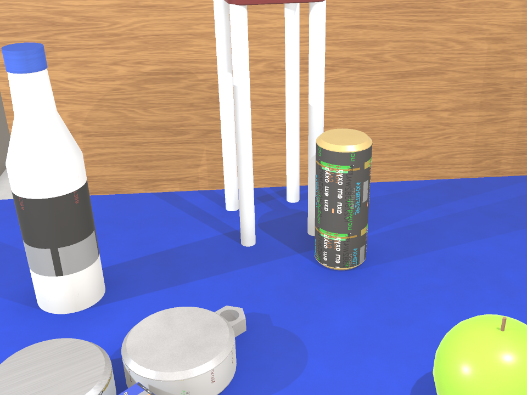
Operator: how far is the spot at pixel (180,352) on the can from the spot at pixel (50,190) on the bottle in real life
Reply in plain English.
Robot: Looks like 6.8 inches.
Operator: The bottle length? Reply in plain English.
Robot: It measures roughly 9.2 inches.
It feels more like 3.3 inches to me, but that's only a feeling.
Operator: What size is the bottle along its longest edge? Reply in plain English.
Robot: It measures roughly 9.2 inches.
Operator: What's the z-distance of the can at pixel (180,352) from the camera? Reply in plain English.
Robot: Roughly 18 inches from the viewpoint.
